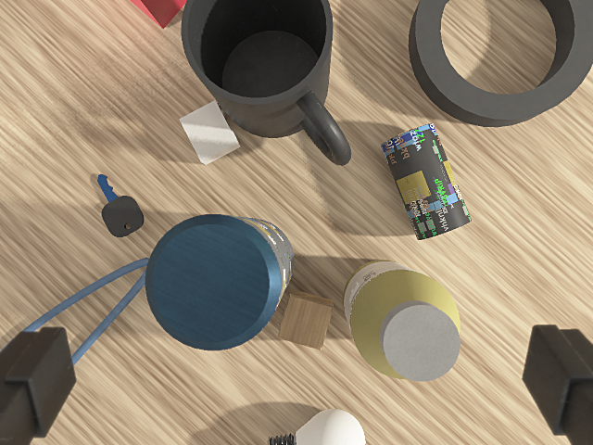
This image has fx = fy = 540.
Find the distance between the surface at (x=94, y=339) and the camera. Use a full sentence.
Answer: The camera sees the surface at (x=94, y=339) at a depth of 33.9 centimetres.
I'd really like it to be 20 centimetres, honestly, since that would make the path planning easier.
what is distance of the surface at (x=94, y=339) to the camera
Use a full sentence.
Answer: The distance from the camera to the surface at (x=94, y=339) is 33.9 centimetres.
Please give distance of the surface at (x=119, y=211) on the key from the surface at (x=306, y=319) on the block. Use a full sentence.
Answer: A straight line from the surface at (x=119, y=211) on the key to the surface at (x=306, y=319) on the block would be 13.5 centimetres long.
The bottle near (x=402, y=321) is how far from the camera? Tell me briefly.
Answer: The depth at the bottle near (x=402, y=321) is 21.2 centimetres.
